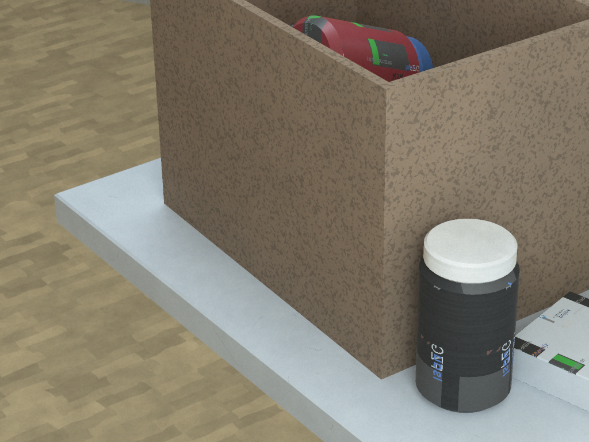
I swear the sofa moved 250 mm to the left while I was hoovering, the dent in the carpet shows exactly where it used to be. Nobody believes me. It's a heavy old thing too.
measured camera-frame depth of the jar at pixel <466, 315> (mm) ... 944
